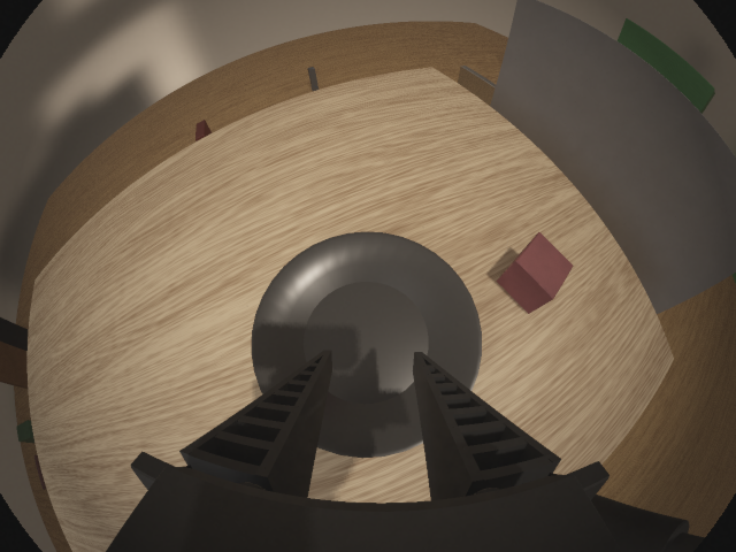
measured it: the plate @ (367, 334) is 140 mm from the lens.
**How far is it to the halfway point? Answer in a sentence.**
It works out to 70 mm.

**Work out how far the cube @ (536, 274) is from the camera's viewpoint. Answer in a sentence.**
The camera is 121 mm from the cube @ (536, 274).

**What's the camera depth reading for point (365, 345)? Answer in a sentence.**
The depth is 138 mm.

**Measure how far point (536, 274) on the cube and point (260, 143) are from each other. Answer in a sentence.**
It comes to 247 mm.

